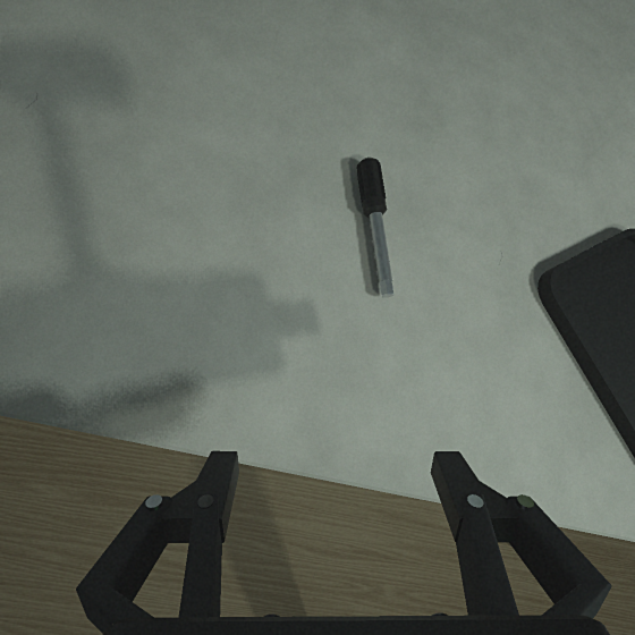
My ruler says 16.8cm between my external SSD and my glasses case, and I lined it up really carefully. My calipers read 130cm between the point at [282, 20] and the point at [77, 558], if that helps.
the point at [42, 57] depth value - 34.6cm
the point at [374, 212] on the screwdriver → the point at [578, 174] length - 30.2cm
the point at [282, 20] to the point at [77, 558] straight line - 130cm
